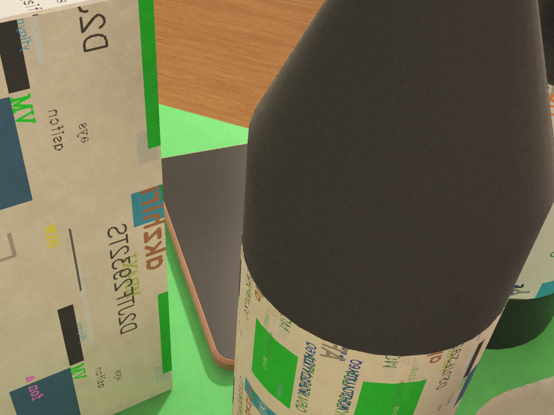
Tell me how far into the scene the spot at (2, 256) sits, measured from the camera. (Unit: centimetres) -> approximately 22.9 cm
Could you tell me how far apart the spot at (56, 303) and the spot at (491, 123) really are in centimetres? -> approximately 17.3 cm
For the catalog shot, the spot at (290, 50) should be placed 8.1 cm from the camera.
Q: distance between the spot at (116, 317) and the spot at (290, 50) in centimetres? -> approximately 182.4 cm
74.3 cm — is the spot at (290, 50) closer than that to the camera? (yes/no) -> no
